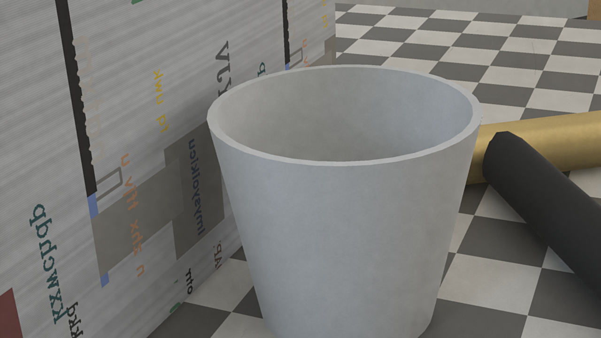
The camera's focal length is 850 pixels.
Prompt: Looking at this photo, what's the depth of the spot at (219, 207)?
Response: Roughly 12.9 in.

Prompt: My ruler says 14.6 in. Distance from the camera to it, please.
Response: 14.6 in.

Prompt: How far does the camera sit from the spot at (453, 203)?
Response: Roughly 11.9 in.

